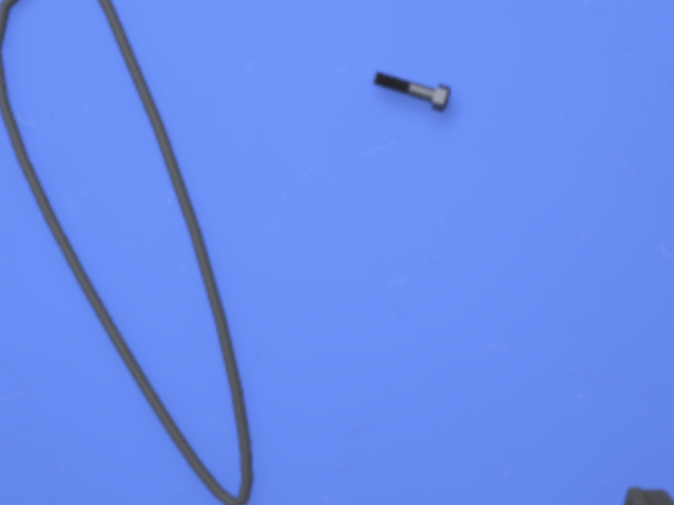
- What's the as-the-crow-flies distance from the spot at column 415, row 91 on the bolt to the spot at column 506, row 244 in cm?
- 5.8 centimetres
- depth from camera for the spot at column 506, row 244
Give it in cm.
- 31.6 centimetres
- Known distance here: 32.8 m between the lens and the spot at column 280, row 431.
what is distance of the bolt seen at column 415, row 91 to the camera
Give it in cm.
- 31.5 centimetres
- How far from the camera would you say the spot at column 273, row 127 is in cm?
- 33.1 centimetres
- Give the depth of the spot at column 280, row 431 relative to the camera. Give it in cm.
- It looks closer to 32.8 centimetres, so I'd double-check that 32.8 m.
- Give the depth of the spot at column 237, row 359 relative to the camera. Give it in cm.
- 33.2 centimetres
